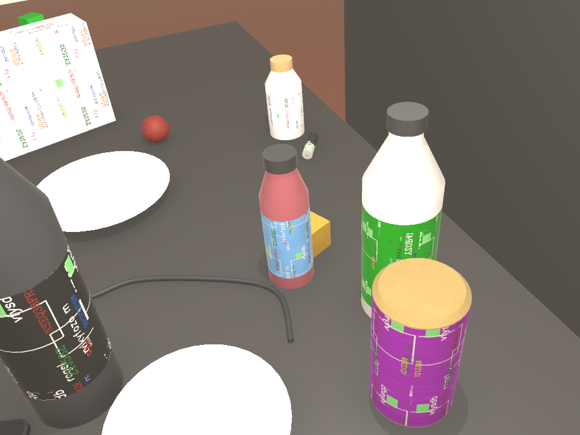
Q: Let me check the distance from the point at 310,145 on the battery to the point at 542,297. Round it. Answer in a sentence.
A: They're about 51 cm apart.
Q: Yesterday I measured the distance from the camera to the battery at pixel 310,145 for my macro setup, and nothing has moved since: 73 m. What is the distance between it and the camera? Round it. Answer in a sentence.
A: It looks closer to 73 cm, so I'd double-check that 73 m.
